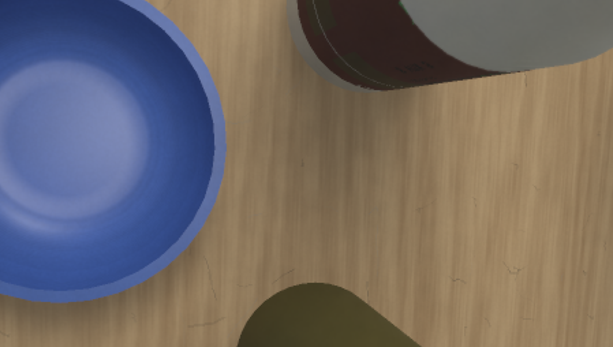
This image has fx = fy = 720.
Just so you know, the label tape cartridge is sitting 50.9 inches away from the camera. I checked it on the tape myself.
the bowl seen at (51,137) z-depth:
7.6 inches
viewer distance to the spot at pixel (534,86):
9 inches
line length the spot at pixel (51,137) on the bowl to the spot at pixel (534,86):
5.7 inches
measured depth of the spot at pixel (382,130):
8.6 inches
